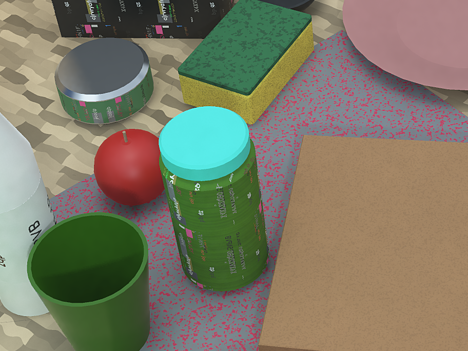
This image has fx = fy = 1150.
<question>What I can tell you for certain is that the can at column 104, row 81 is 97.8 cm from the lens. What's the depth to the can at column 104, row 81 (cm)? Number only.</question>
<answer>97.8</answer>
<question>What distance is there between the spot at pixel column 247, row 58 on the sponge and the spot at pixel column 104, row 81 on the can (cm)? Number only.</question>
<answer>12.3</answer>
